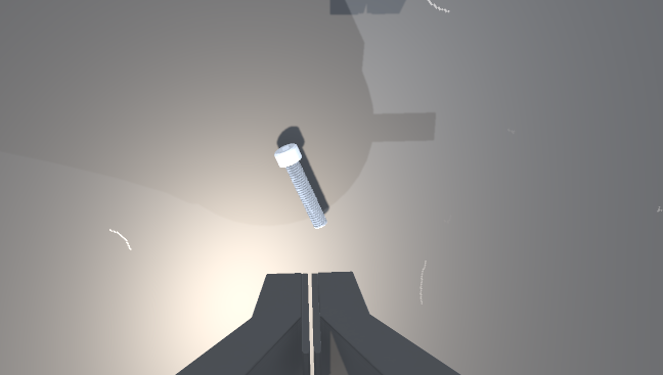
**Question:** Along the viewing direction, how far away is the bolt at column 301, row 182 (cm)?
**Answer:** 18.4 cm

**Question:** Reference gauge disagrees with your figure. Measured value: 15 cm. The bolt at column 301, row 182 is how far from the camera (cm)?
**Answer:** 15 cm

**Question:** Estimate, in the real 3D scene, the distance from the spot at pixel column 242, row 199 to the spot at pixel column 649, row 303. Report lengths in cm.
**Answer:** 15.1 cm

